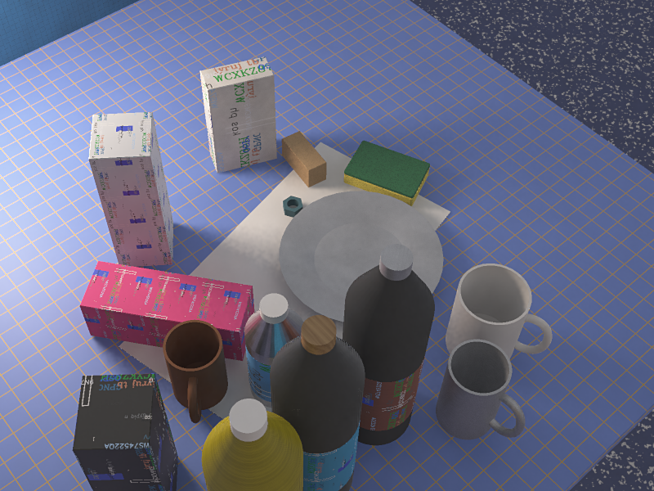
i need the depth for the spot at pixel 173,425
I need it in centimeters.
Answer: 102.5
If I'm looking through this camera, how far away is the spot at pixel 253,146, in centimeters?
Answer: 124.1
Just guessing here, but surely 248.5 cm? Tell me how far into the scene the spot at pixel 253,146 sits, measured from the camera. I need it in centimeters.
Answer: 124.1
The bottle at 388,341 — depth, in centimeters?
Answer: 82.9
